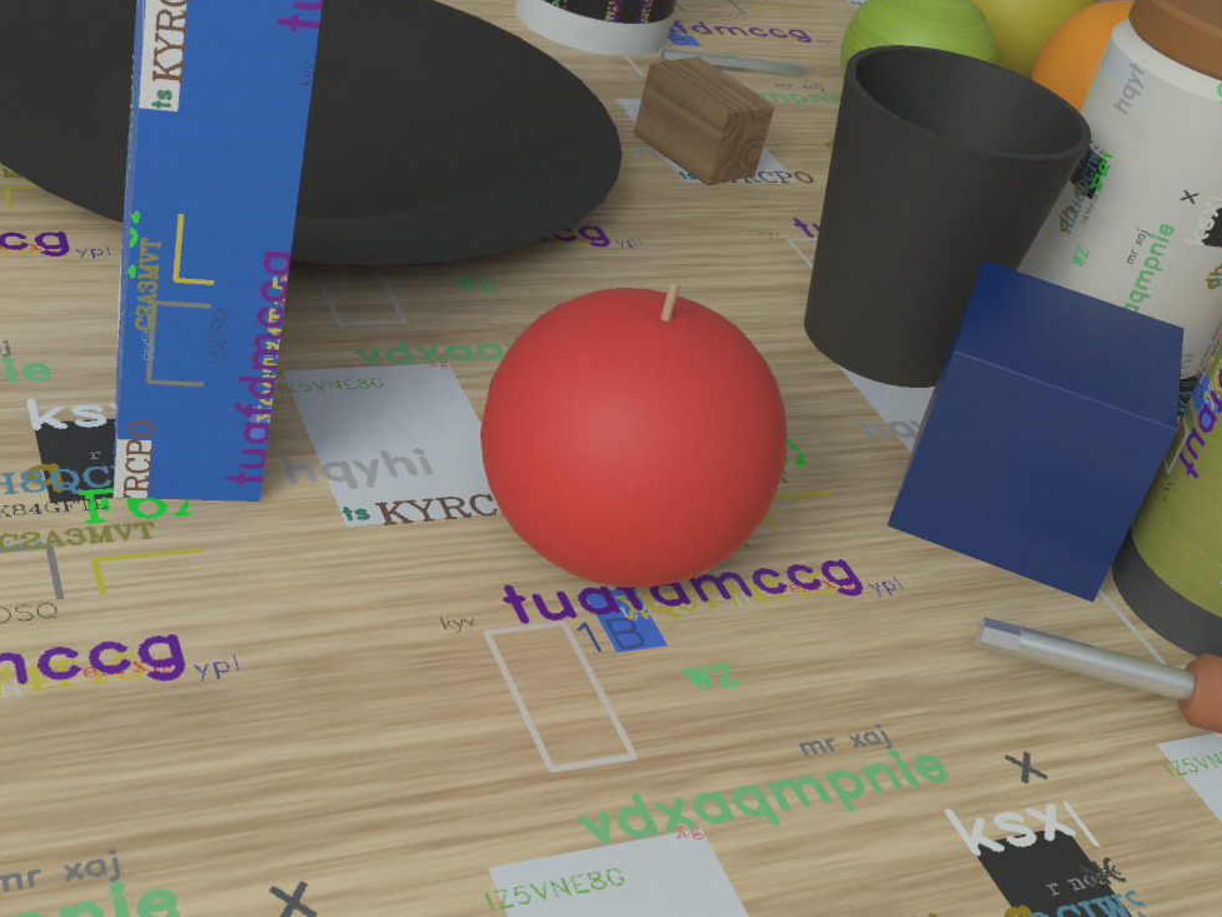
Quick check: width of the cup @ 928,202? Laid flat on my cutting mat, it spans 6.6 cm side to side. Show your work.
Real span = 6.6 cm (your figure)
There's nothing to calculate: the width is 6.6 cm.
